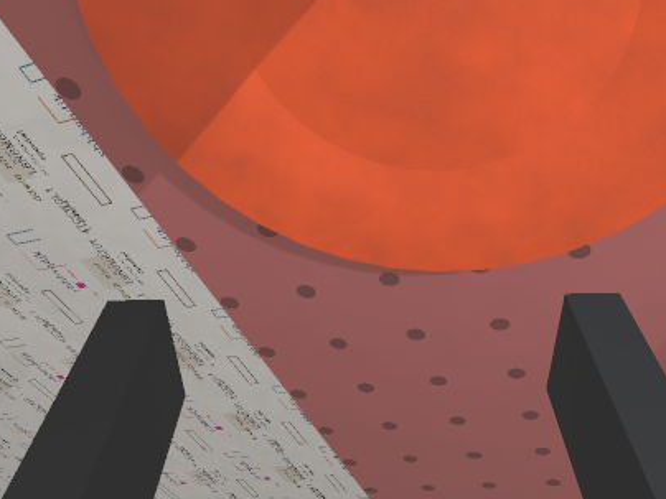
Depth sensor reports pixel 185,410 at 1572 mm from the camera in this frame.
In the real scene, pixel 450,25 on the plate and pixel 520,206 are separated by 76 mm, point to point.
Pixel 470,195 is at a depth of 243 mm.
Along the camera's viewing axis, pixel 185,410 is 1572 mm out.
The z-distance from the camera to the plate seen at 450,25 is 200 mm.
